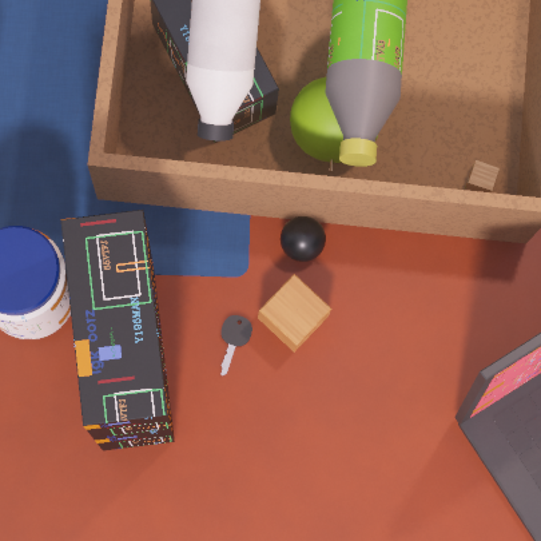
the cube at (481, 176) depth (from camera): 4.7 feet
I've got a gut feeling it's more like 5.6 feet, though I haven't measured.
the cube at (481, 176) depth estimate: 4.7 feet
